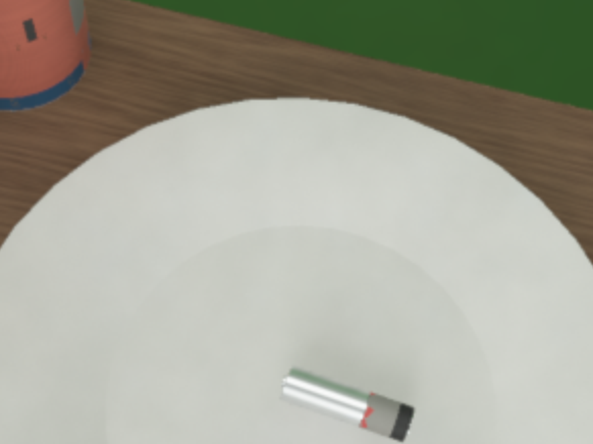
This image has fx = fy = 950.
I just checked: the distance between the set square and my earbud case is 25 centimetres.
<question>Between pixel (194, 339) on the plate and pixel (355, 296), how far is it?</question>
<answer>Approximately 6.8 centimetres.</answer>
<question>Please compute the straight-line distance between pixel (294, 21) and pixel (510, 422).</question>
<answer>Approximately 66.8 centimetres.</answer>
